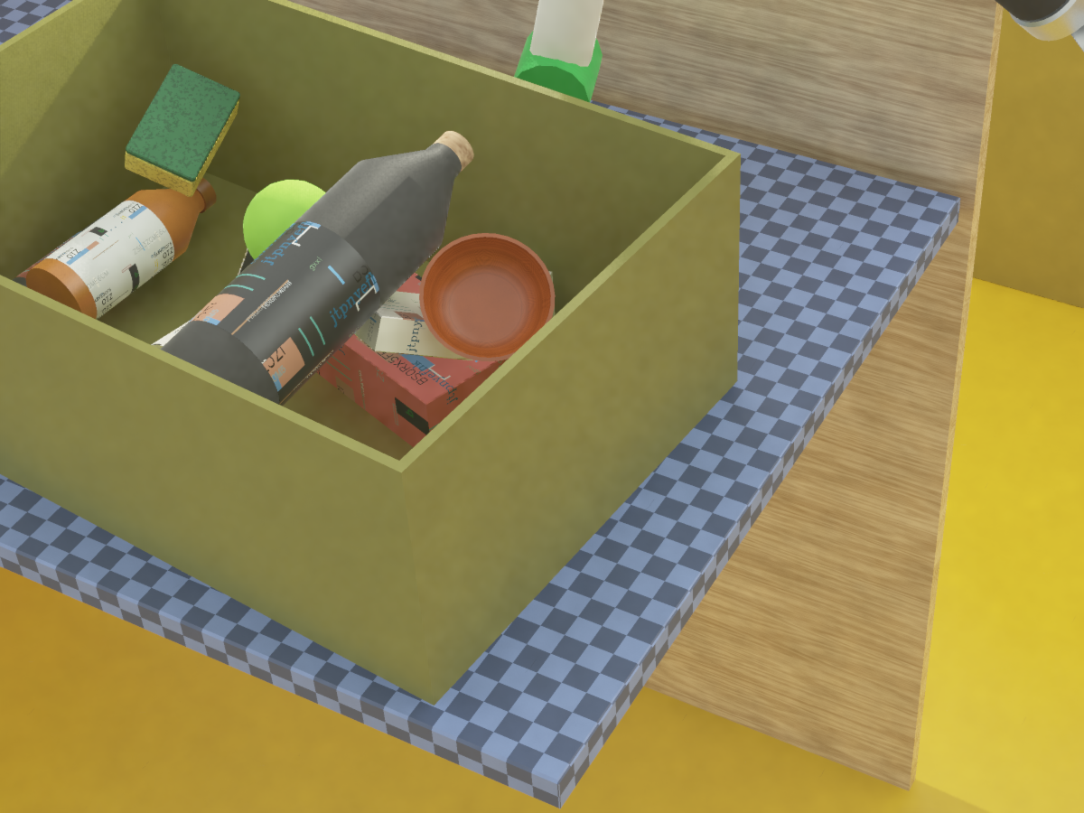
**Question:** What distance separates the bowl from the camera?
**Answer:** 1.47 m

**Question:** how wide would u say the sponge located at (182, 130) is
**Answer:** 0.07 m

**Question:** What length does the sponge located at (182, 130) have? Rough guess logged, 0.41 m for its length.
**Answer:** 0.1 m

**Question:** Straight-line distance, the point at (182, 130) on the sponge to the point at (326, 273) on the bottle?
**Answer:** 0.34 m

